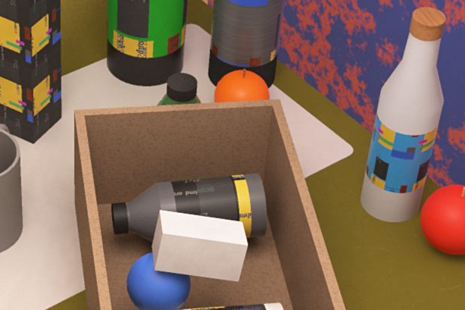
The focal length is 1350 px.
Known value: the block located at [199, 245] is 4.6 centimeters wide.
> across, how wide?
4.6 centimeters.
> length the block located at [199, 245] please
7.2 centimeters.
